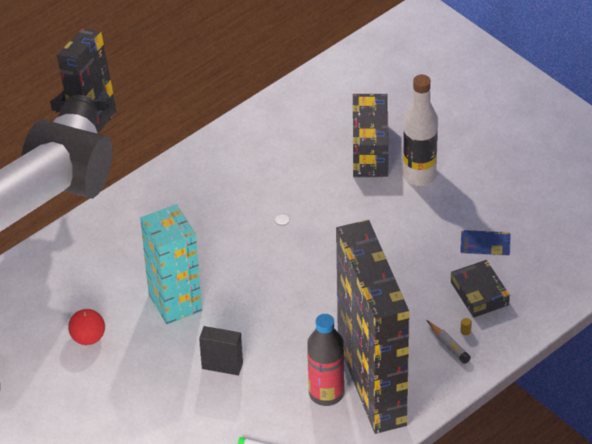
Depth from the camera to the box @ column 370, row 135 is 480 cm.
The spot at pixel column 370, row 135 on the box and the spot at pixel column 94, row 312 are 73 cm apart.
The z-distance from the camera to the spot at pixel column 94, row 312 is 452 cm.
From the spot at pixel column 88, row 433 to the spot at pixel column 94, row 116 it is 67 cm.
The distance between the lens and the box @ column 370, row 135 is 480 cm.
